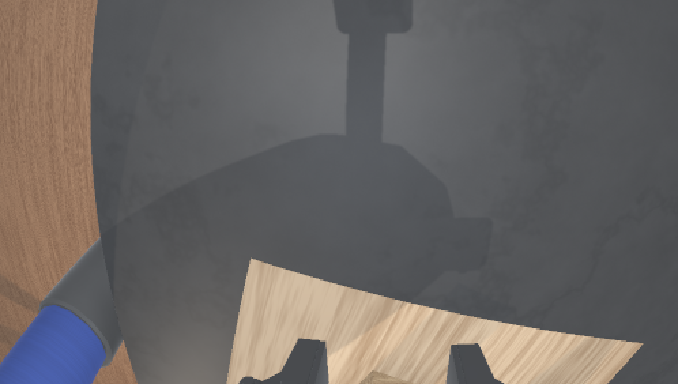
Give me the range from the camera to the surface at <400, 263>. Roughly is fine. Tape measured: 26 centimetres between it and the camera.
26 centimetres from the camera.
